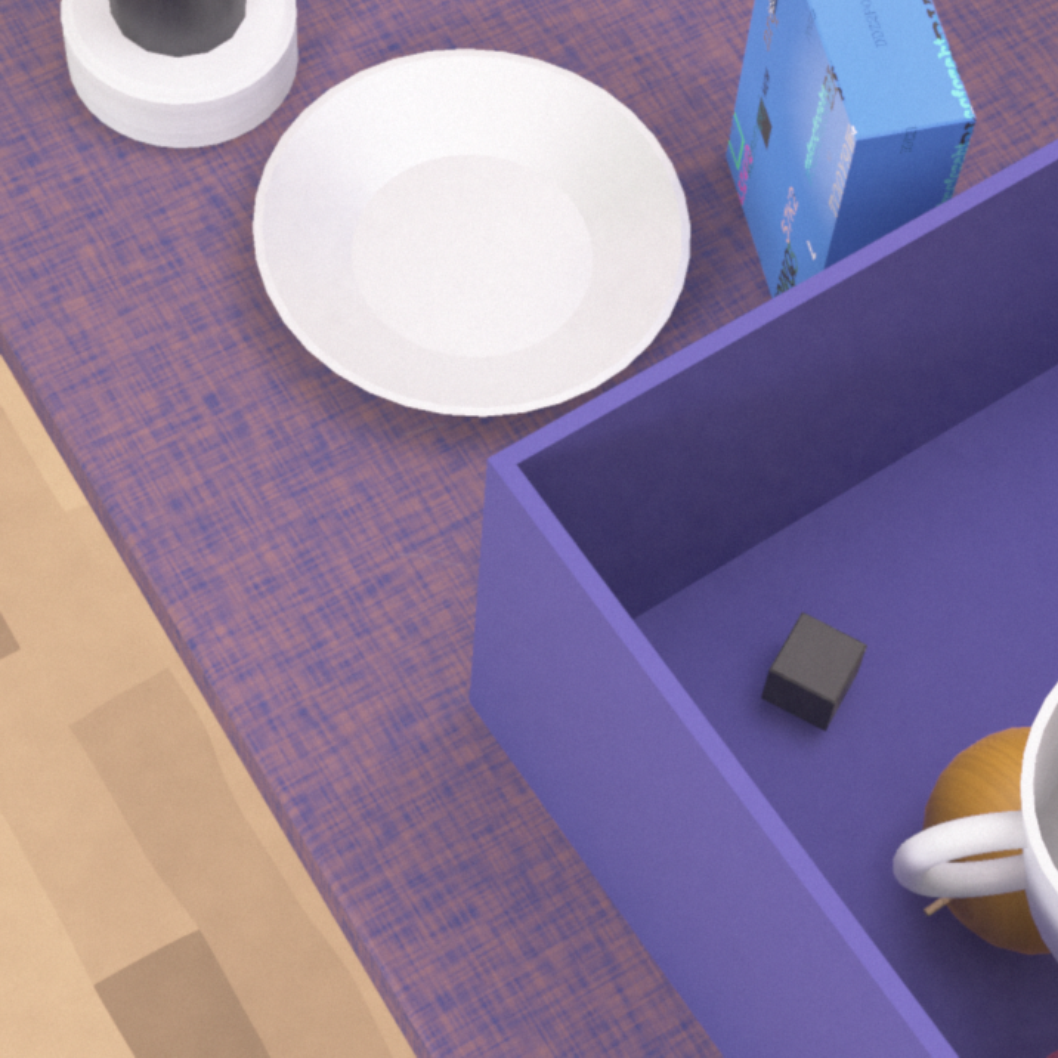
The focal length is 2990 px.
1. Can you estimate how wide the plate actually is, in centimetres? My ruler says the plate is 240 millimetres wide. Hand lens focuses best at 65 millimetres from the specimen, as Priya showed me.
24 centimetres wide.
